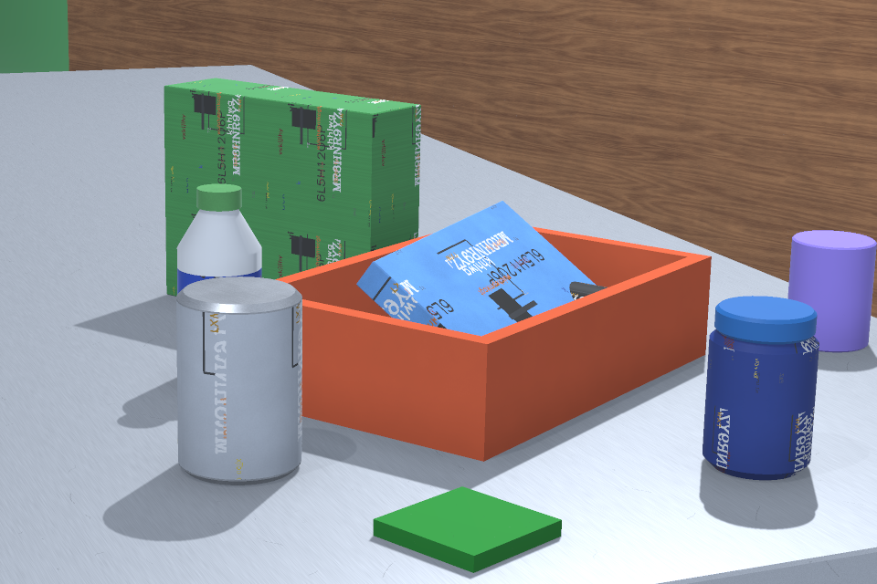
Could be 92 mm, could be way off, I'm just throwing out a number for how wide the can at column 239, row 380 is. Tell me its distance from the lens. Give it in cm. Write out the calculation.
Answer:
Actual size: about 7.3 cm
Edge pixels: (177, 380), (301, 380)
Apparent size = 301 - 177 = 124 px
Focal length: about 1880 px
Depth = focal length * actual size / apparent size = 1880 * 7.3 / 124 = 110.7 cm
